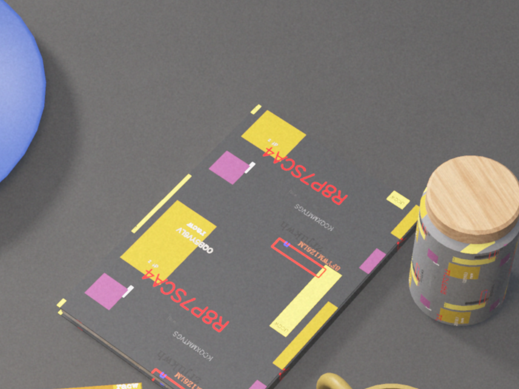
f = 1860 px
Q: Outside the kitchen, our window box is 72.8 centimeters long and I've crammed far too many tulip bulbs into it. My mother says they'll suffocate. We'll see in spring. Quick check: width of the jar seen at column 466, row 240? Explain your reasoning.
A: Depth ≈ 121.7 cm
Endpoints: (416, 229), (515, 252)
Apparent span = sqrt((515 - 416)^2 + (252 - 229)^2) = 102 px
Actual span = depth * apparent span / focal length = 121.7 * 102 / 1860 = 6.7 cm
